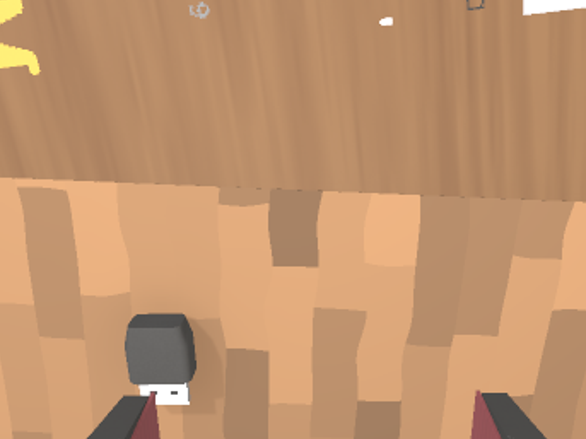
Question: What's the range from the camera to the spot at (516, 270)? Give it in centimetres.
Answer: about 16.3 centimeters

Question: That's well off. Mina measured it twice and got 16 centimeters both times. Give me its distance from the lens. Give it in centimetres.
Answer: 16 centimeters

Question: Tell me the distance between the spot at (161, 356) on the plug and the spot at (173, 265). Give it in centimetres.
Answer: about 2.5 centimeters

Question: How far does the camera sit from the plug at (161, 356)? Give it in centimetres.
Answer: about 16.3 centimeters

